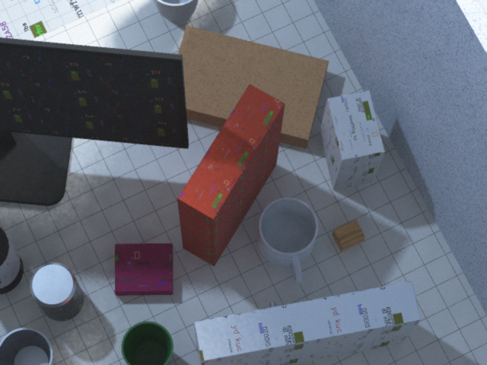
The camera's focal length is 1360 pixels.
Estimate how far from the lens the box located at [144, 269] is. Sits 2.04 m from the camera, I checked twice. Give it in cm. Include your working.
Distance from the camera = 204.0 cm, as given
Answer: 204.0 cm
